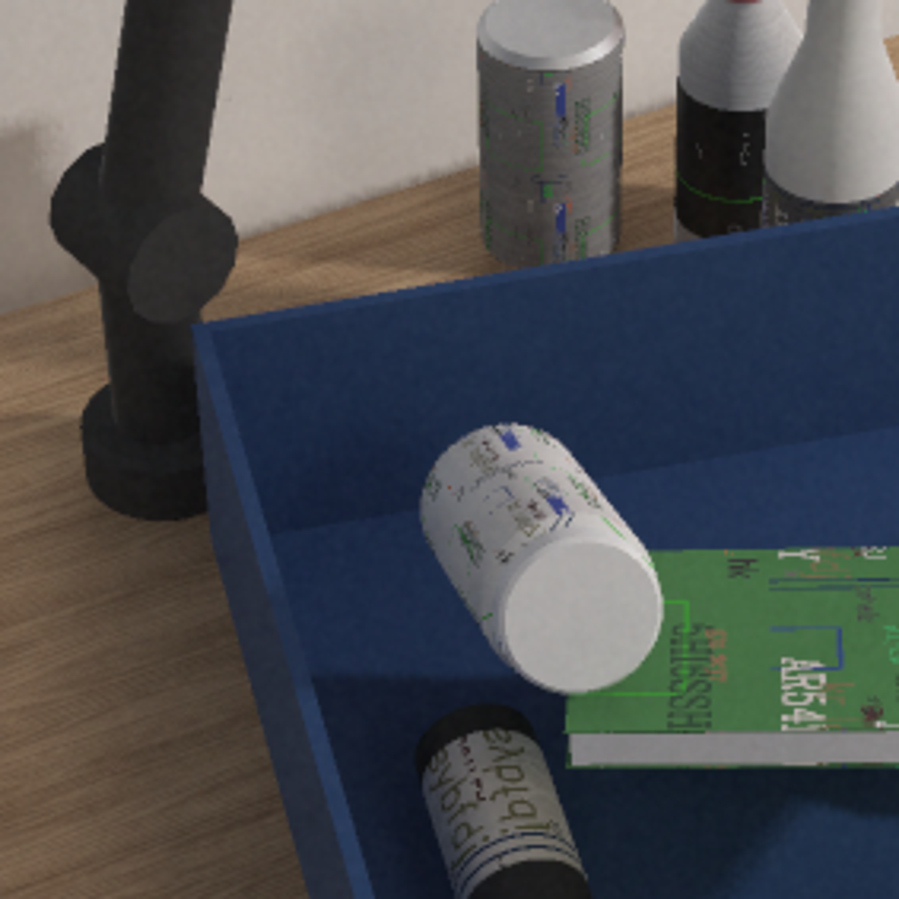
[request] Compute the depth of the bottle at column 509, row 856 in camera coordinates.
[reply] About 1.39 metres from the camera.
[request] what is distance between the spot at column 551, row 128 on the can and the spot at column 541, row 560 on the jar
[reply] Around 0.38 metres, point to point.
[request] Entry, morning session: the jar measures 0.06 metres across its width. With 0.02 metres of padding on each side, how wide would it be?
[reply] Going by the figure you gave, it's 0.1 metres.
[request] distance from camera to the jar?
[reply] The camera is 1.27 metres from the jar.
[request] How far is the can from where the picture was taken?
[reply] The camera is 1.57 metres from the can.
